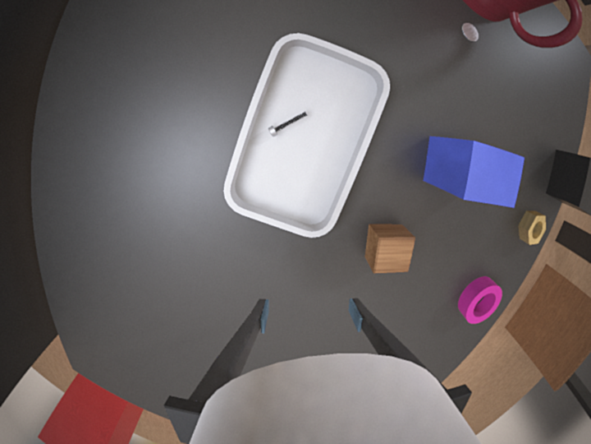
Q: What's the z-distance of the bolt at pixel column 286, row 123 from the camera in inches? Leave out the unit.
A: 6.4
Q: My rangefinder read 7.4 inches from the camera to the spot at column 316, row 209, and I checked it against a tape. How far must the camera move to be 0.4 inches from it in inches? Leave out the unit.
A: 7
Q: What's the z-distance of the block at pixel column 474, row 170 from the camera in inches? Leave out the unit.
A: 4.8
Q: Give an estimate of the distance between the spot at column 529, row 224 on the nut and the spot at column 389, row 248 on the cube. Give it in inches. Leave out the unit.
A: 6.9
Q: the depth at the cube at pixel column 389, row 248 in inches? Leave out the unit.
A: 6.7
